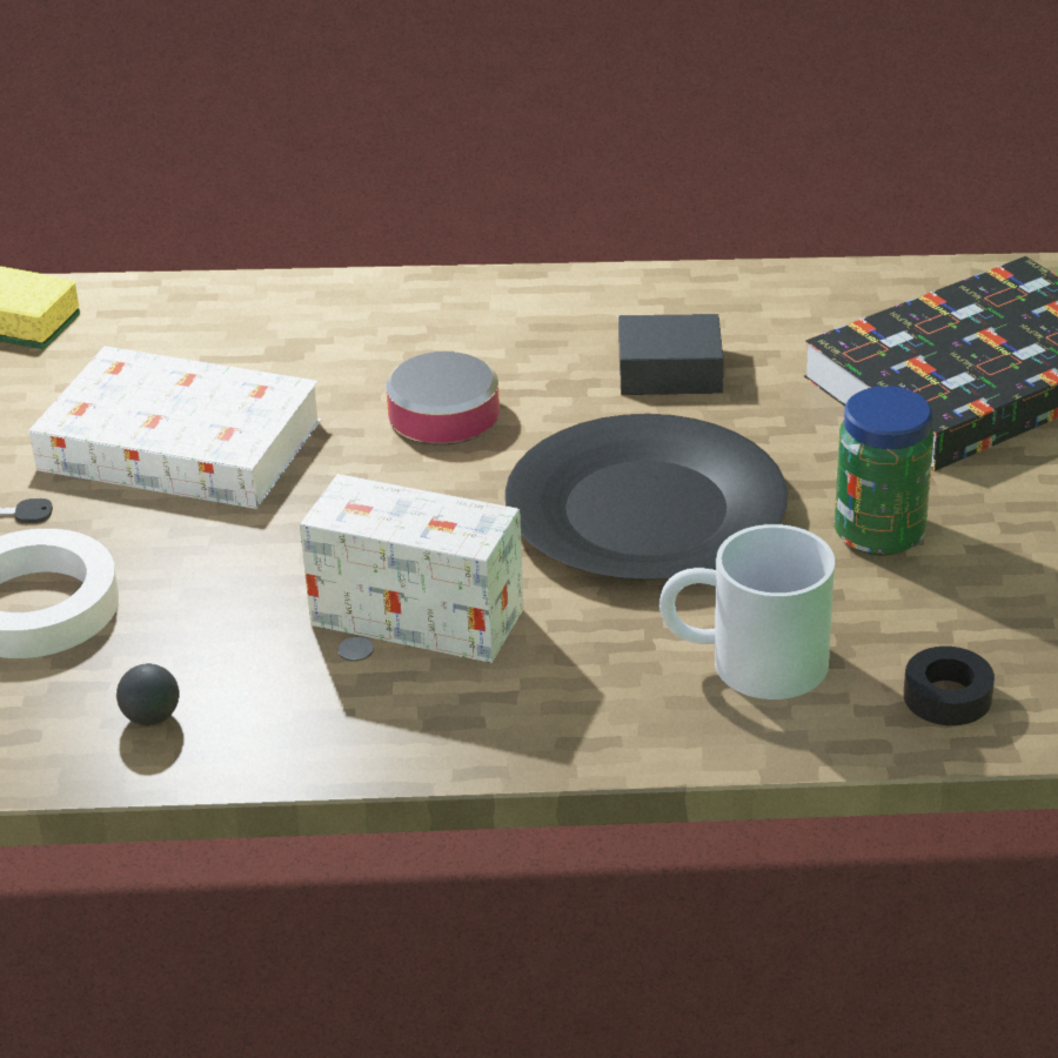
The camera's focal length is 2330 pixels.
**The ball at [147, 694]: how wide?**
roughly 0.04 meters

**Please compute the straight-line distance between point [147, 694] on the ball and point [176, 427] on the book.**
roughly 0.3 meters

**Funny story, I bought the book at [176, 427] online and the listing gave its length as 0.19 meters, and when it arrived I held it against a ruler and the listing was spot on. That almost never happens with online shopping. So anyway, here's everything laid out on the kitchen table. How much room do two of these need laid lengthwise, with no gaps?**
0.38 meters

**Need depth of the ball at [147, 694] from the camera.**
roughly 1.51 meters

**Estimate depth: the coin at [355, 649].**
roughly 1.59 meters

